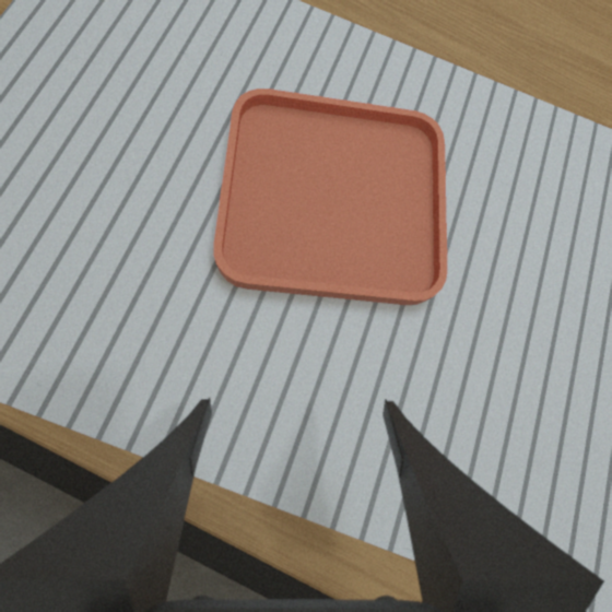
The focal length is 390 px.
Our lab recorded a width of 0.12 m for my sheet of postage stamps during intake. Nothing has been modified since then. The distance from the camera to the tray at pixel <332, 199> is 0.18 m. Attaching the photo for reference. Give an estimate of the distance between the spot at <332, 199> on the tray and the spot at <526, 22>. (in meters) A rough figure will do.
0.17 m
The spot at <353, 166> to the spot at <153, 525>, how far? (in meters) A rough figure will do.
0.16 m
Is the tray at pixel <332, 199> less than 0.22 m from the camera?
yes
